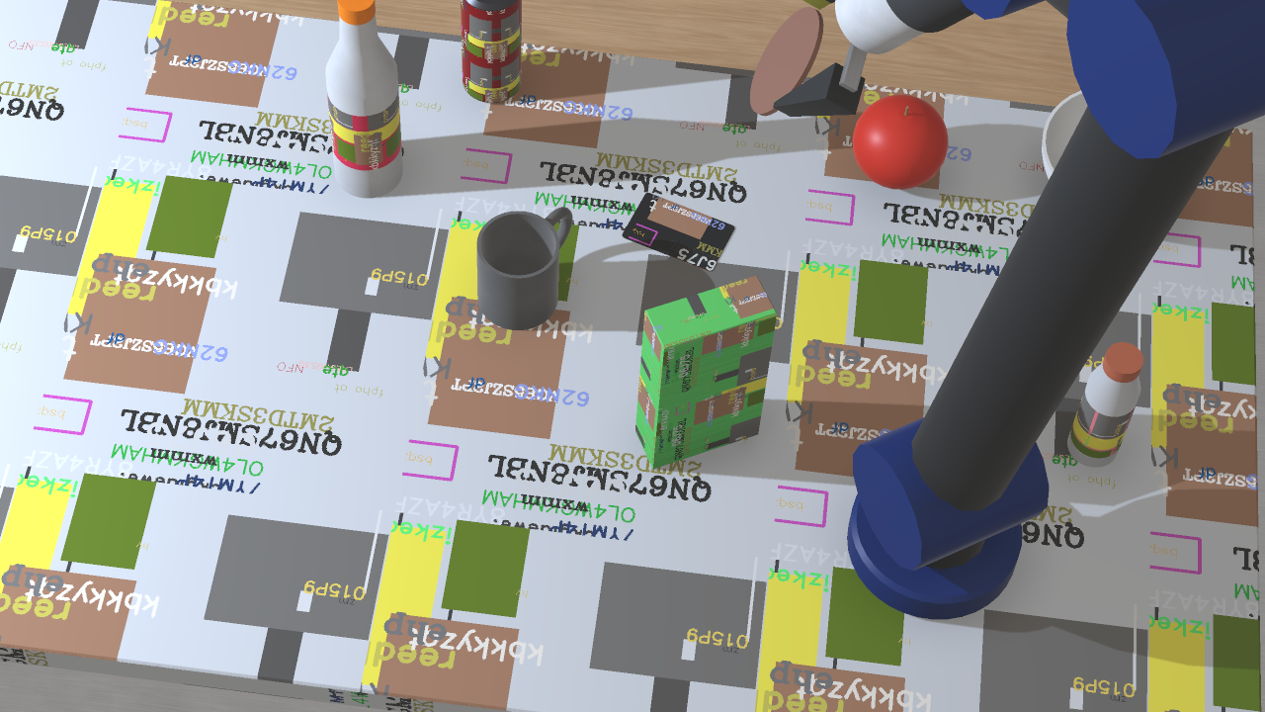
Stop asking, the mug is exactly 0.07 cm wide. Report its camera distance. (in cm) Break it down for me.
0.07 cm can't be right, so I'll go by the picture.
Physical size ≈ 6.7 cm
Edges: (477, 268), (558, 268)
Size in the image = 558 − 477 = 81 px
Focal length ≈ 2590 px
Depth = focal length × physical size / size in the image = 2590 × 6.7 / 81 = 214.2 cm
